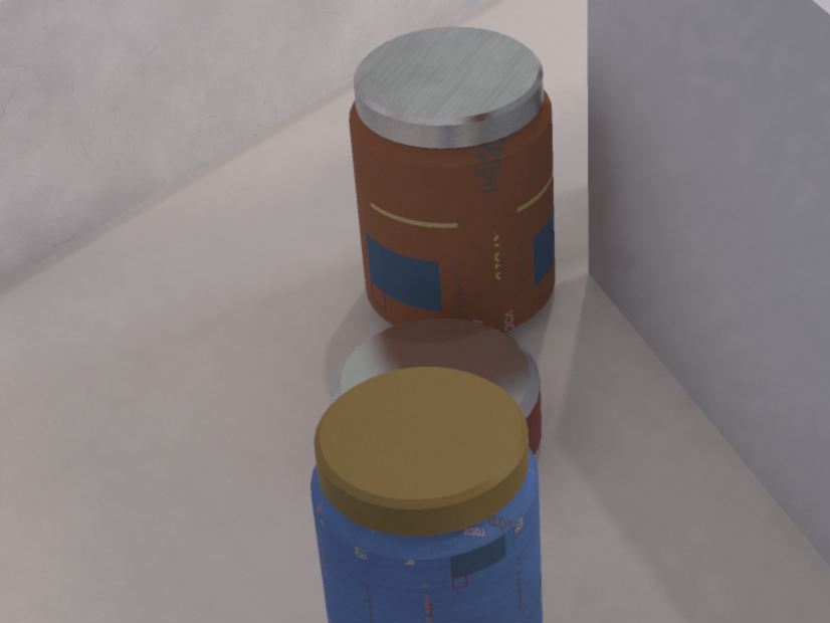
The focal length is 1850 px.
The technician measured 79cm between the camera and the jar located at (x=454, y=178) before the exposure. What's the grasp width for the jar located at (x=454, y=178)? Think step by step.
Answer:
Distance ≈ 79.0 cm (from the question)
Endpoints: (355, 181), (553, 177)
Size in the image = √((553 − 355)² + (181 − 177)²) = 198 px
Real size = distance × size in the image / focal length = 79.0 × 198 / 1850 = 8.5 cm
